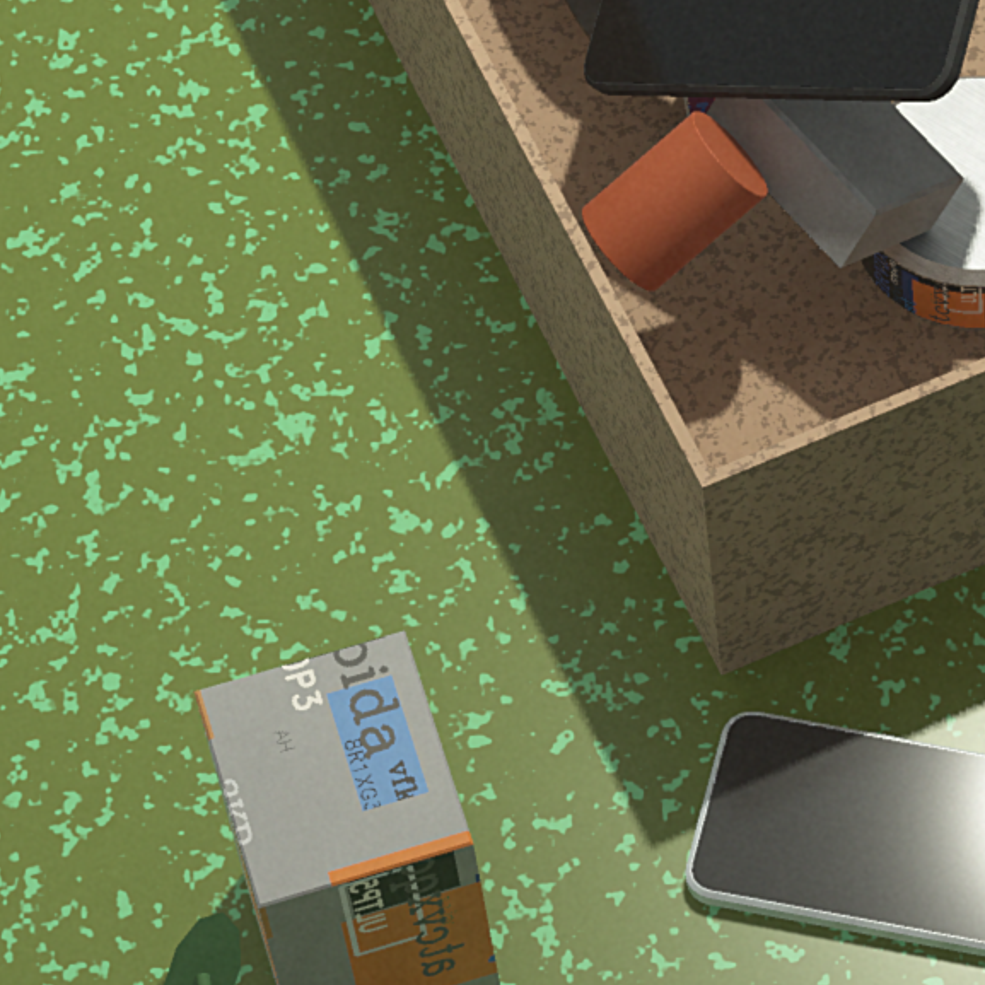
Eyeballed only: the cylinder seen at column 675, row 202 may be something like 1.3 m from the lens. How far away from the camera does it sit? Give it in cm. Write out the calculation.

Physical size ~ 3.5 cm
Edge pixels: (639, 161), (710, 244)
Size in pixels = sqrt((710 - 639)**2 + (244 - 161)**2) = 109 px
Focal length ~ 5580 px
Distance from the camera = focal length * physical size / size in pixels = 5580 * 3.5 / 109 = 179.2 cm
